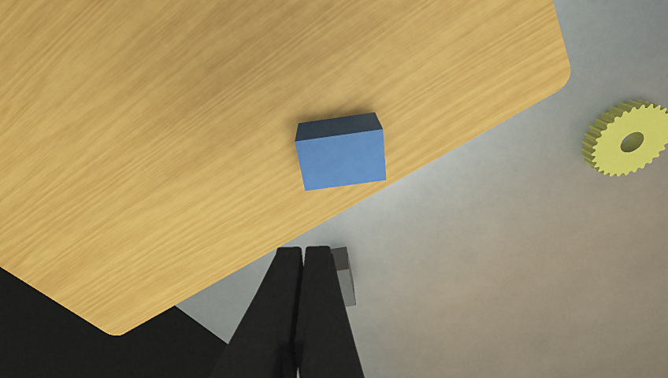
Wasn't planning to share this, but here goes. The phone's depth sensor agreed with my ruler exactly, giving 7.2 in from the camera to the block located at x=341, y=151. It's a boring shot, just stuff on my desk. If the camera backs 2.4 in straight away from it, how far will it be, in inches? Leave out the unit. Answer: 9.6
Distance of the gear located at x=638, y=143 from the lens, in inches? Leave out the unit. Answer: 8.4
